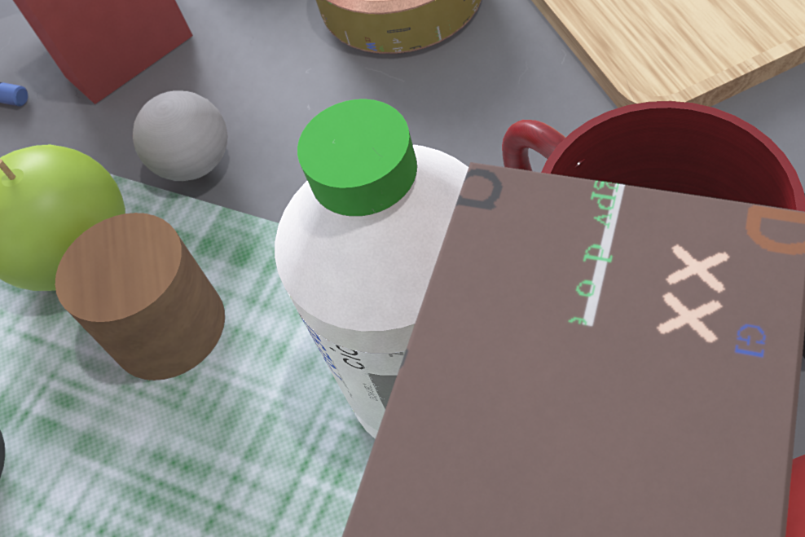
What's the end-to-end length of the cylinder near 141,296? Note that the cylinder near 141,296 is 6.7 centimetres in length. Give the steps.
Physical size = 6.7 cm (given)
So the length is 6.7 cm.
